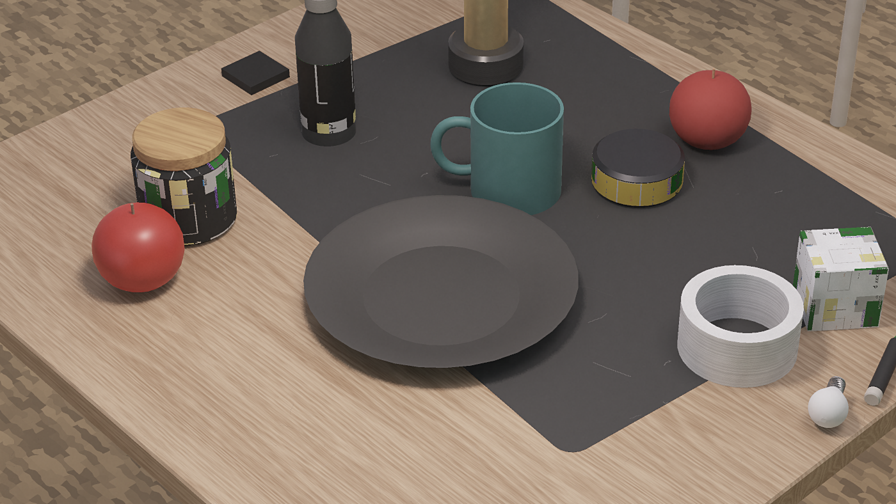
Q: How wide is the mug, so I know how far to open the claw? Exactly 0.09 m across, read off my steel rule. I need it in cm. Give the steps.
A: Real size ~ 9.0 cm (as stated)
There's nothing to calculate: the width is 9.0 cm.
